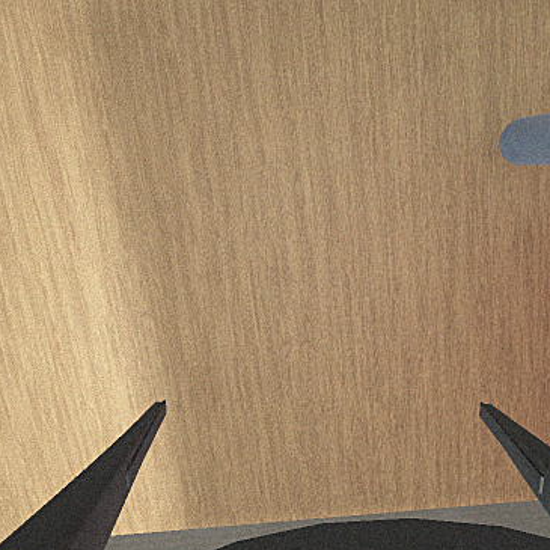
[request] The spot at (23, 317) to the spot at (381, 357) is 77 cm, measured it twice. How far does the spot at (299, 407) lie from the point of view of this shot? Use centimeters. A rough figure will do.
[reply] 106 cm
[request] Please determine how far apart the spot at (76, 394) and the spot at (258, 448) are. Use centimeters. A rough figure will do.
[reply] 42 cm
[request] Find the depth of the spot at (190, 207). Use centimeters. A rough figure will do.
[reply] 97 cm
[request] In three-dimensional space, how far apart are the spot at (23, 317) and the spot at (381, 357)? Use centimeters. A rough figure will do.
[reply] 77 cm
